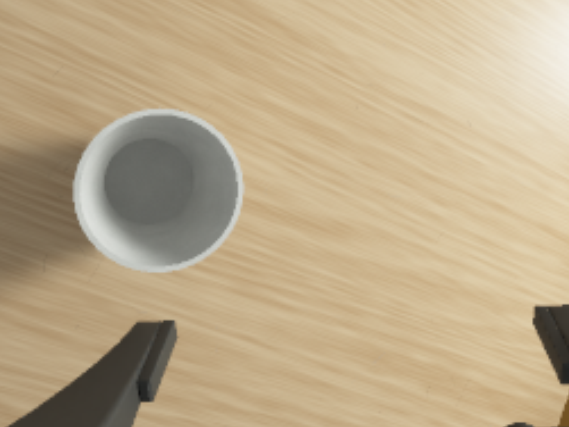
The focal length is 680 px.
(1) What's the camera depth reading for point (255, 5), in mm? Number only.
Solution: 445
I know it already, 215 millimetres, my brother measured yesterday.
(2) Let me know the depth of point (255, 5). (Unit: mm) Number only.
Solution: 215
